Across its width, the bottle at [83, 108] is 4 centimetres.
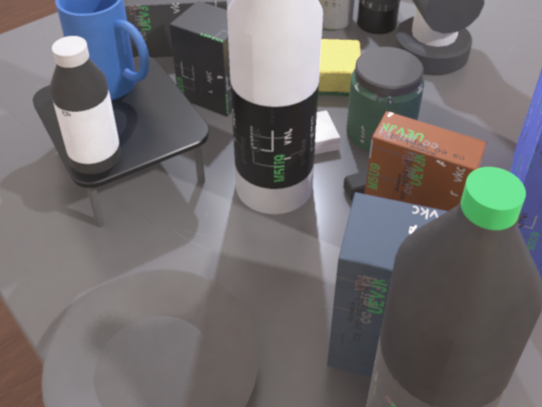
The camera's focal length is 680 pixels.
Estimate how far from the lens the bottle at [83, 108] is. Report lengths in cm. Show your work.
Actual size = 4.0 cm (from the question)
Edge pixels: (56, 111), (109, 98)
Apparent size = sqrt((109 - 56)^2 + (111 - 98)^2) = 55 px
Distance from the camera = focal length * actual size / apparent size = 680 * 4.0 / 55 = 49.5 cm
